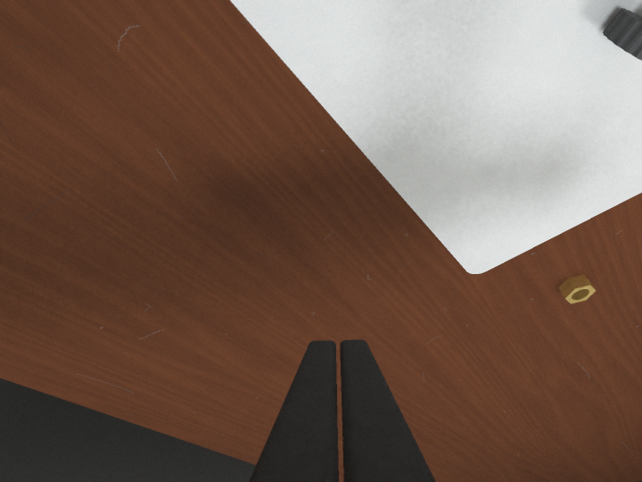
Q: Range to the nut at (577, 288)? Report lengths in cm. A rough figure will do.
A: 29 cm
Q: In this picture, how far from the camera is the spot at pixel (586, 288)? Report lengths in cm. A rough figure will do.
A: 29 cm
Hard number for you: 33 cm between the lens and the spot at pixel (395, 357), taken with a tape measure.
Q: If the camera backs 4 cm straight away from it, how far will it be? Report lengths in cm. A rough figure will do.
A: 37 cm
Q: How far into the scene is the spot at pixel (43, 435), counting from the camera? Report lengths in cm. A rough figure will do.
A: 191 cm
